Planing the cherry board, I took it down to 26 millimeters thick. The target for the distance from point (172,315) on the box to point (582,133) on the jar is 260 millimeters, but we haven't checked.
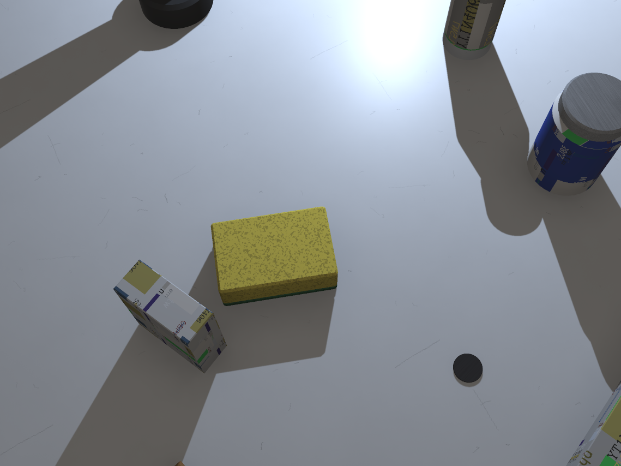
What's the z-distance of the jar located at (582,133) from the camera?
Close to 584 millimeters.
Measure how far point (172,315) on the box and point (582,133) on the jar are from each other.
They're about 353 millimeters apart.
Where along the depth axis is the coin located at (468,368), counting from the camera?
Roughly 604 millimeters from the viewpoint.
